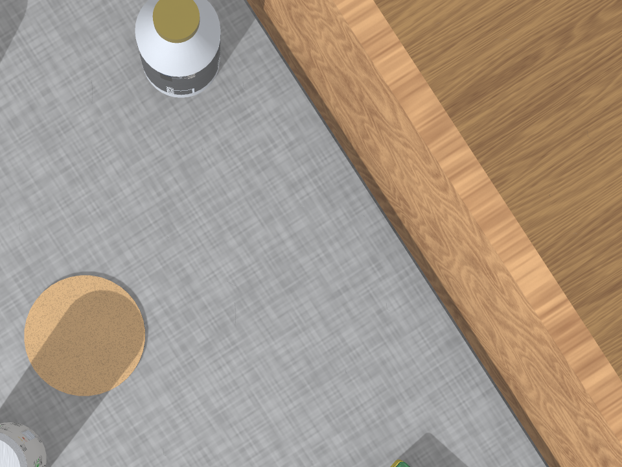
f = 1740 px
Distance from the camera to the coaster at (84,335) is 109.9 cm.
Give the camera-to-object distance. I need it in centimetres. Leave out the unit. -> 109.9
